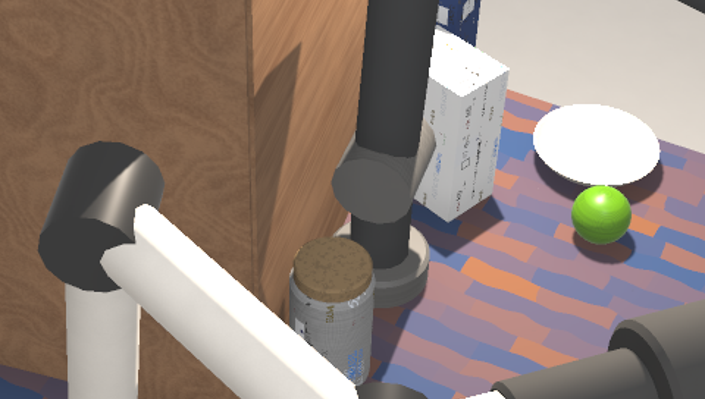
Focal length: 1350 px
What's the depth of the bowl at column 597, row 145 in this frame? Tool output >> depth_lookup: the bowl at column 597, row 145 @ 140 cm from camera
140 cm from the camera.
